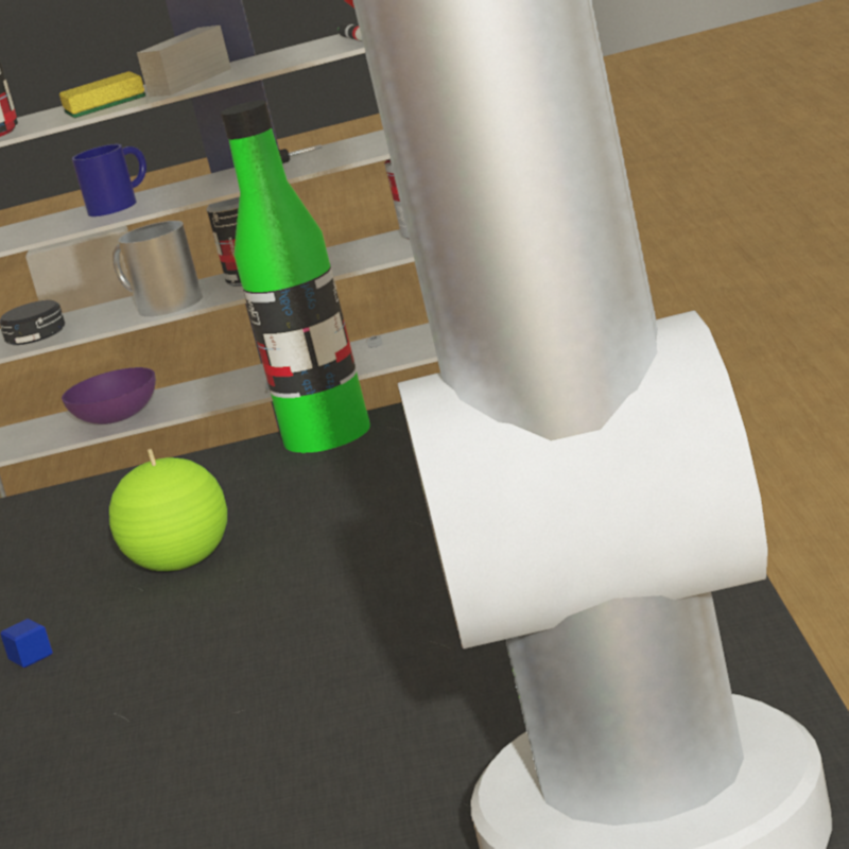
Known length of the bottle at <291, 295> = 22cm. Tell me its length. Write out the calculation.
Real size: about 22.0 cm (as stated)
Answer: 22.0 cm
